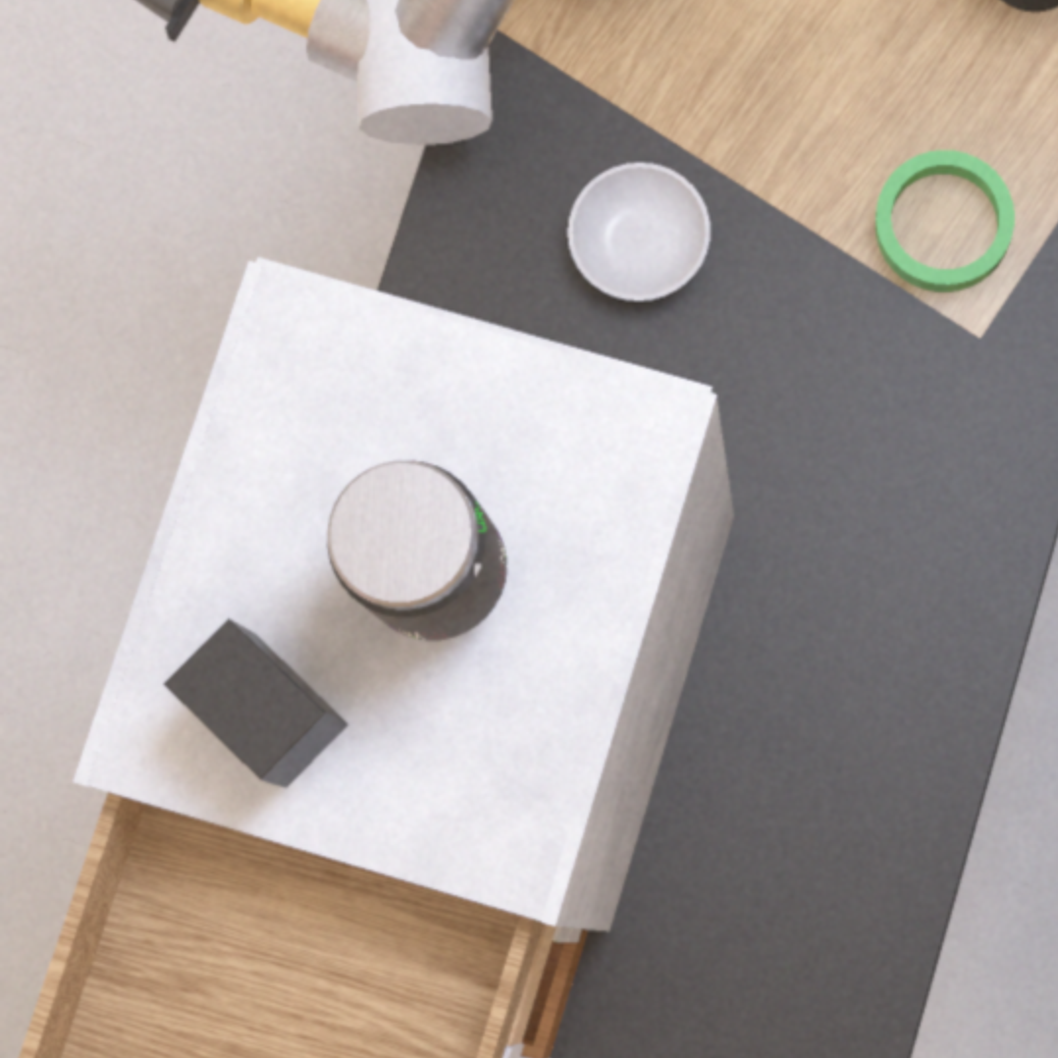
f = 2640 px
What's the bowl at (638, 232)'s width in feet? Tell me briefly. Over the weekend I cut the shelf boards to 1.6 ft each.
0.3 ft wide.

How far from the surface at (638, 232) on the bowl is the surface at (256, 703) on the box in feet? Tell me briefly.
It comes to 2.1 ft.

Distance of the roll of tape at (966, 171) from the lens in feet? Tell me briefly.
Approximately 6.1 ft.

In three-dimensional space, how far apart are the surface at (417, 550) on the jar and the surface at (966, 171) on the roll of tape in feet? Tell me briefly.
About 2.3 ft apart.

